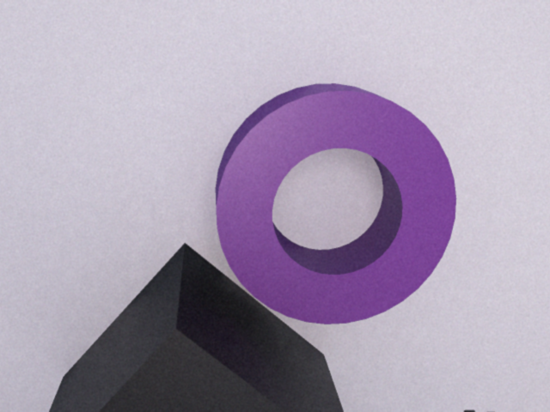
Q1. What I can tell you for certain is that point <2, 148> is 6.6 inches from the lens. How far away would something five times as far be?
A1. 33 inches

